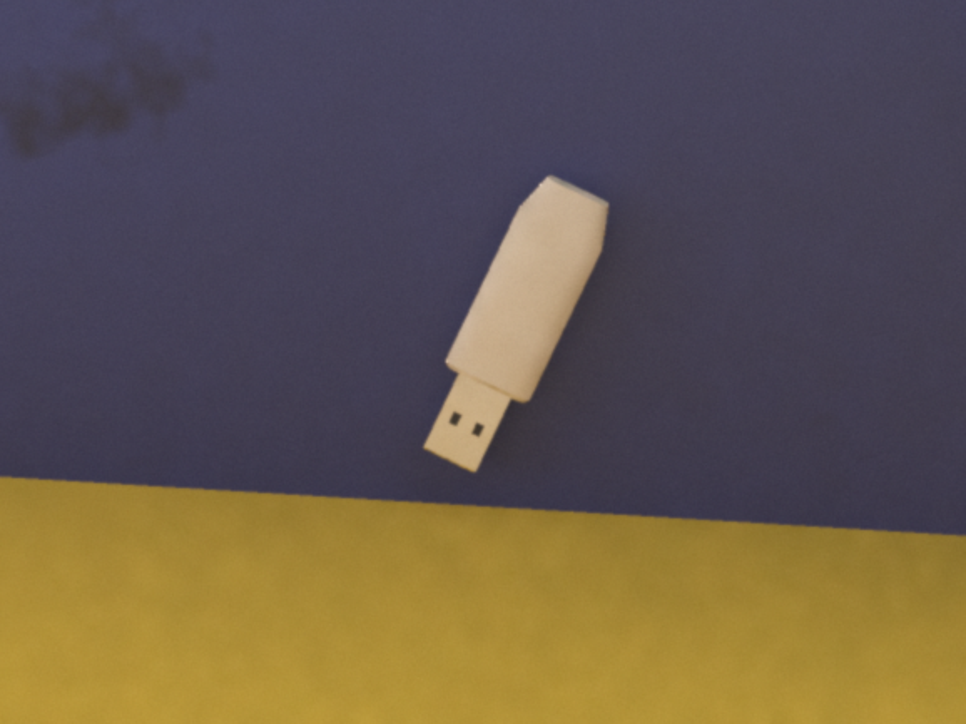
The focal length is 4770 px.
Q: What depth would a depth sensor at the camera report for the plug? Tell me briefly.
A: 66.5 cm or so.
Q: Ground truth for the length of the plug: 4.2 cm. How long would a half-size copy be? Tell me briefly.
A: That comes to 2.1 cm.
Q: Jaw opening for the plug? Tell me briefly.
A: 1.3 cm
